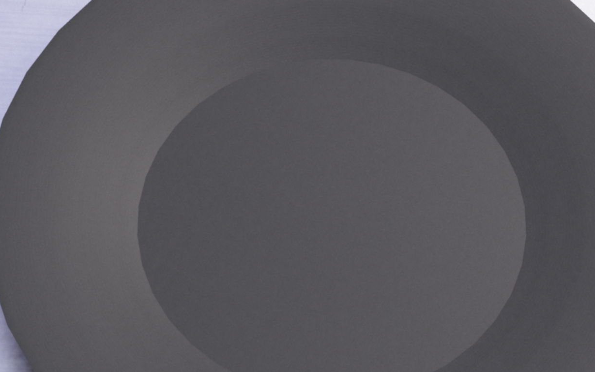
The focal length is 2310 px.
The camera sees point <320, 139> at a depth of 0.695 m.
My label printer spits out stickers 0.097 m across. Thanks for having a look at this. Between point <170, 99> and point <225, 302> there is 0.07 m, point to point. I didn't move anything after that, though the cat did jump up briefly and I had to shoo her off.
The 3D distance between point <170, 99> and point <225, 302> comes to 0.07 m.
